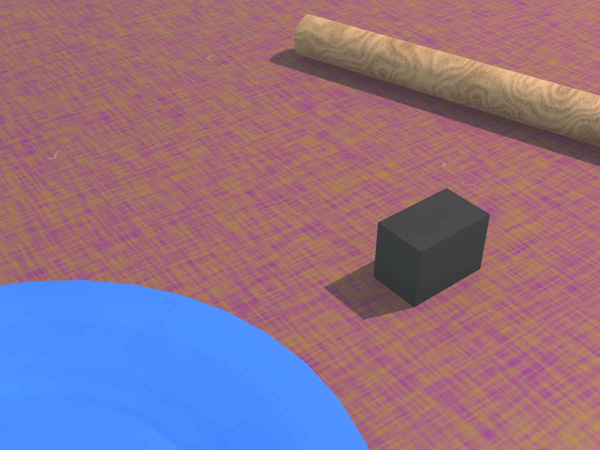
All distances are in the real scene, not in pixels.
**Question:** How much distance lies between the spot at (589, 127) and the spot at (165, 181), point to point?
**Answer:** 8.4 inches

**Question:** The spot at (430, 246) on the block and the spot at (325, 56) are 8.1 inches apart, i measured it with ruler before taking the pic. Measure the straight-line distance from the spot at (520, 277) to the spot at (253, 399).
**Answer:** 5.3 inches

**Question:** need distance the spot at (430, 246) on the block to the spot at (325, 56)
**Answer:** 8.1 inches

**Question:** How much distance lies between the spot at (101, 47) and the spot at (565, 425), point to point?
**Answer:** 14.3 inches

